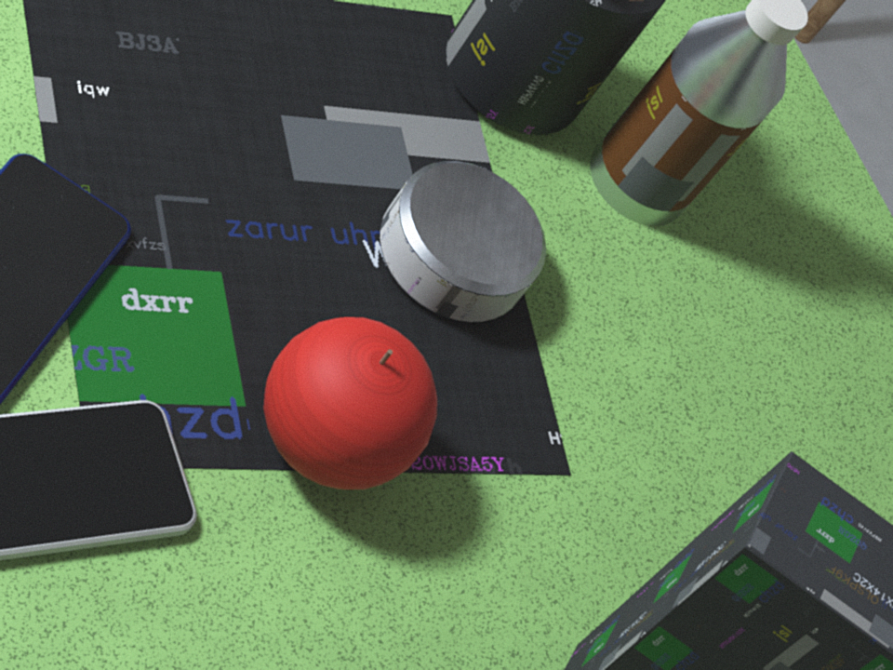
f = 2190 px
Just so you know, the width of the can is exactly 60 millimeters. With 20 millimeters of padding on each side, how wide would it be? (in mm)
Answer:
It works out to 100 millimeters.
